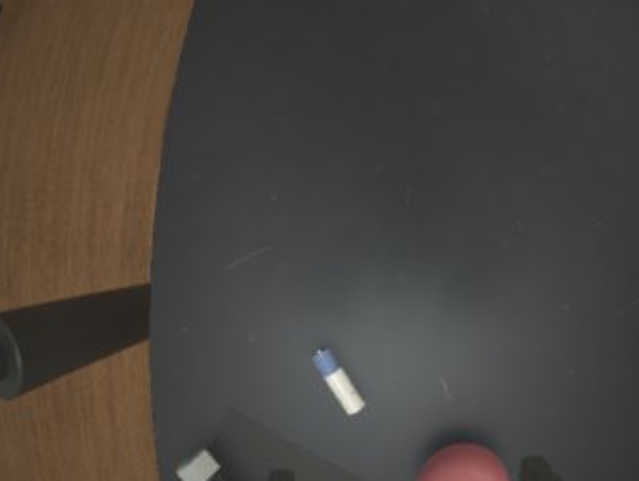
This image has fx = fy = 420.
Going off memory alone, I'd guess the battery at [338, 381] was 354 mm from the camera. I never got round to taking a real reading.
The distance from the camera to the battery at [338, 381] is 276 mm.
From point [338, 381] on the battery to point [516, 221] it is 169 mm.
